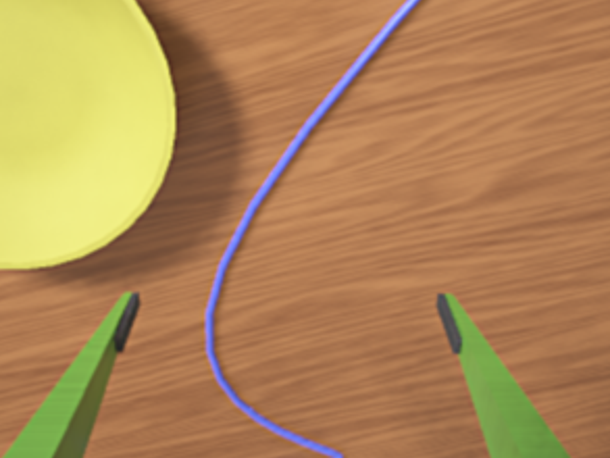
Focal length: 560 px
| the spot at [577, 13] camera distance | 22.4 centimeters |
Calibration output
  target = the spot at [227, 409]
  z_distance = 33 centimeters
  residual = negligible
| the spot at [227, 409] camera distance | 33 centimeters |
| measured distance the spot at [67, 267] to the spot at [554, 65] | 24.3 centimeters |
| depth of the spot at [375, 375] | 32.3 centimeters |
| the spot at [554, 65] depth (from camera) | 23.6 centimeters |
